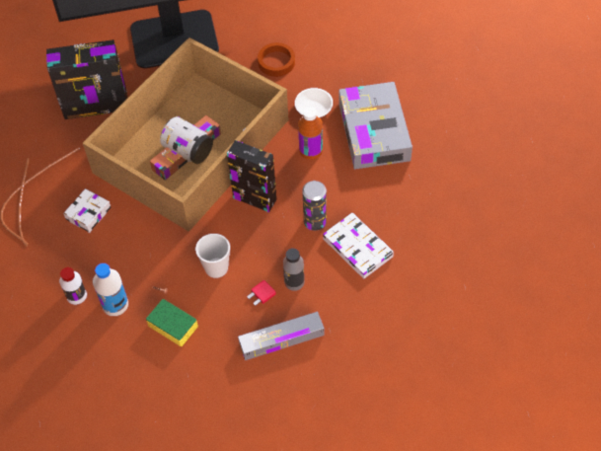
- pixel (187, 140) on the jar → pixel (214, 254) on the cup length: 0.3 m
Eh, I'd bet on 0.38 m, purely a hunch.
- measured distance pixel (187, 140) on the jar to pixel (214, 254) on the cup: 0.3 m
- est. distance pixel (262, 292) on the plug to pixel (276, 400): 0.25 m
